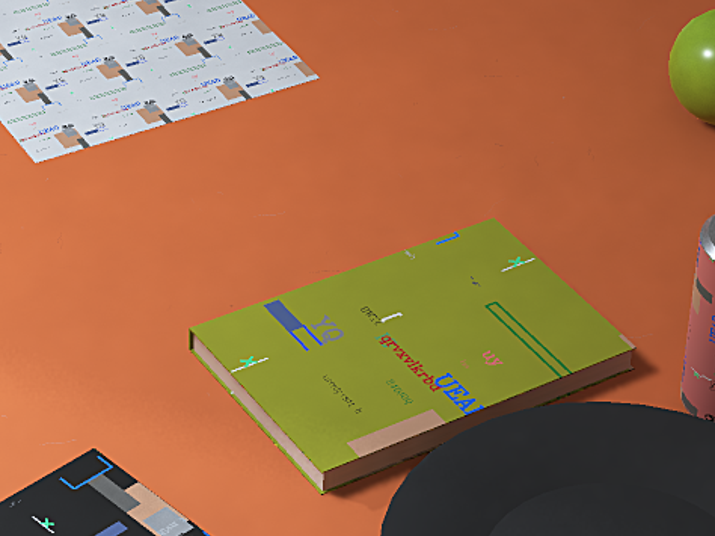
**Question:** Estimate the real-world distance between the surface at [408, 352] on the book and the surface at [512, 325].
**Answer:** Approximately 0.07 m.

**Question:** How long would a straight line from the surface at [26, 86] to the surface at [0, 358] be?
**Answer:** Looks like 0.28 m.

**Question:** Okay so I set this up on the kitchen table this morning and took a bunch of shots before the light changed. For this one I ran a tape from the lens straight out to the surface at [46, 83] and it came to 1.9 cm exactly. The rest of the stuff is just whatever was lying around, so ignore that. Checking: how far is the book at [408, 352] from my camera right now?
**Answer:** Roughly 1.65 m from the viewpoint.

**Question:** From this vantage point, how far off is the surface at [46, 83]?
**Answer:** Roughly 1.89 m. The 1.9 cm figure must have the wrong number or unit.

